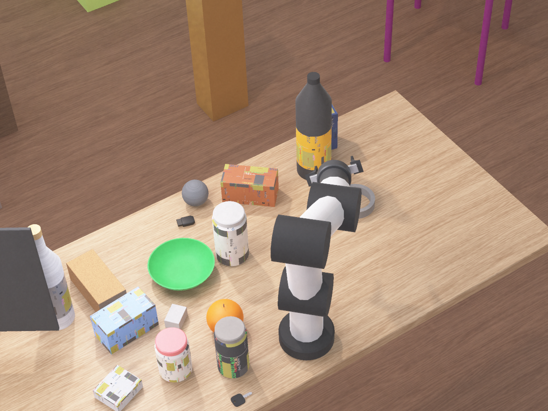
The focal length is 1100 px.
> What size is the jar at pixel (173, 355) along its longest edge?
0.12 meters
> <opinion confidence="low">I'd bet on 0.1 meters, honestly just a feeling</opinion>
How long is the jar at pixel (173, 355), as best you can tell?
0.12 meters
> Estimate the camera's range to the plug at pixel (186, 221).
2.69 meters
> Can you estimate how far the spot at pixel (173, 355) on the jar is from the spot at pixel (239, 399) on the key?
0.17 meters
